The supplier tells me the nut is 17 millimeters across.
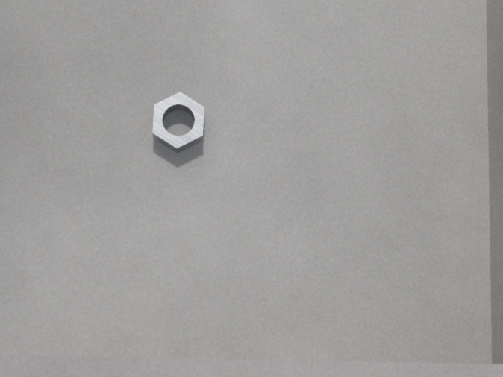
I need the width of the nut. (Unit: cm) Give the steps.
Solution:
Physical span = 1.7 cm (as stated)
There's nothing to calculate: the width is 1.7 cm.
